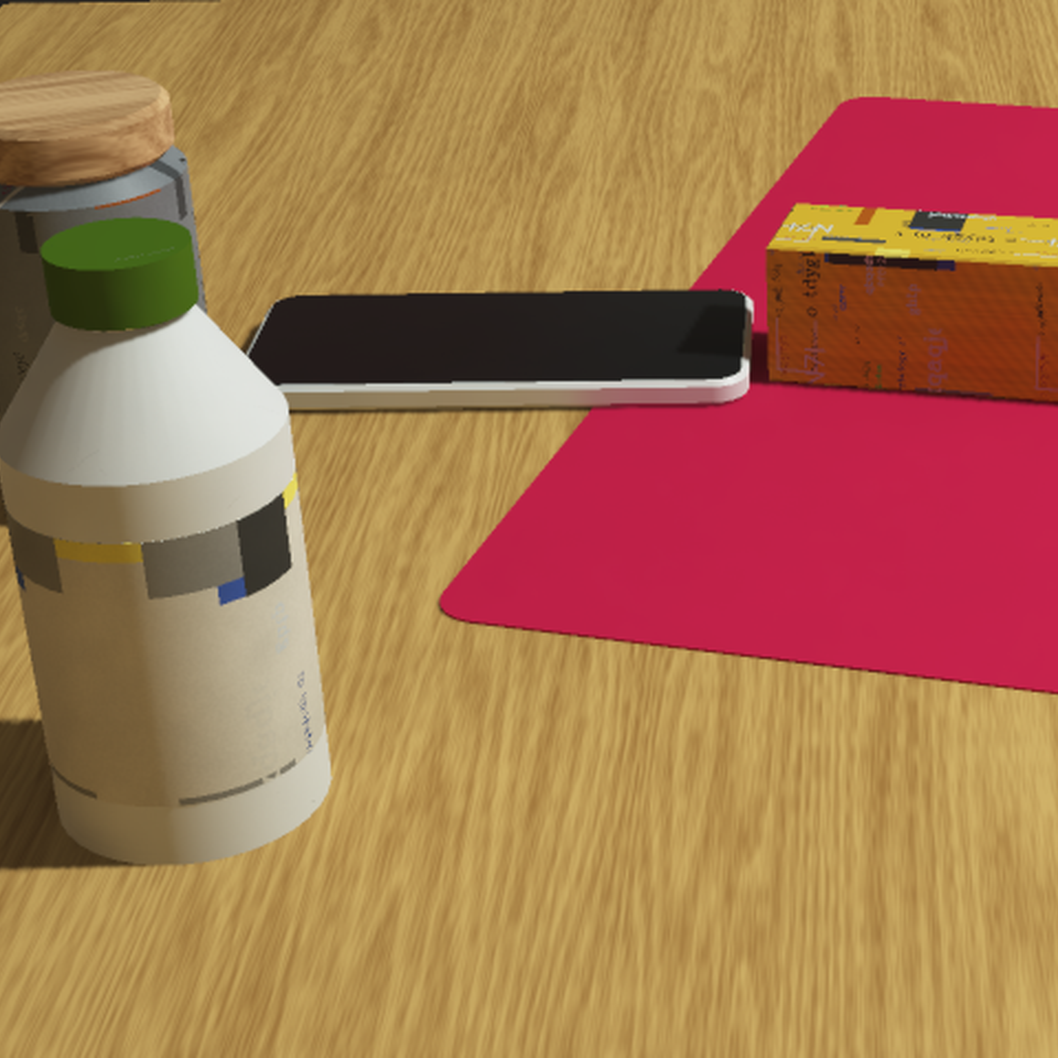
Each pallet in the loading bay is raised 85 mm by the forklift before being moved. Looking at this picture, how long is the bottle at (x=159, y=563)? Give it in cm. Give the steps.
Depth ≈ 54.5 cm
Edge pixels: (107, 221), (213, 858)
Apparent size = √((213 − 107)² + (858 − 221)²) = 646 px
Focal length ≈ 2590 px
Real size = depth × apparent size ÷ focal length = 54.5 × 646 ÷ 2590 = 13.6 cm
